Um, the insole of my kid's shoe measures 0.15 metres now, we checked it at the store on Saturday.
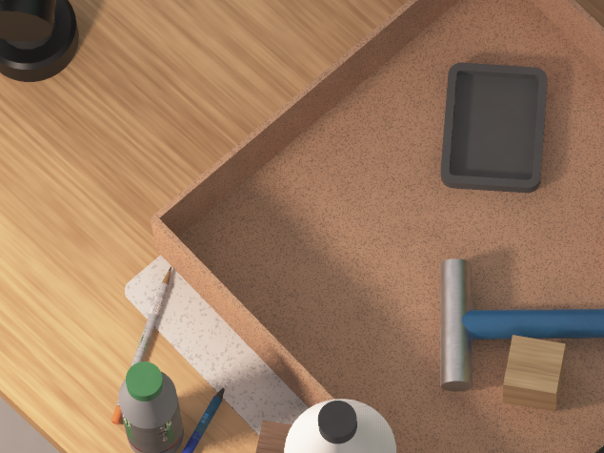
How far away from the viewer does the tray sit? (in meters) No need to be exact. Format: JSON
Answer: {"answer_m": 3.8}
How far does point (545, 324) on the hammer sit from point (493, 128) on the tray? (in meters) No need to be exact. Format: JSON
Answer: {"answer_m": 0.2}
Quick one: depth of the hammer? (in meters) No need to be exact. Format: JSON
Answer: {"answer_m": 3.7}
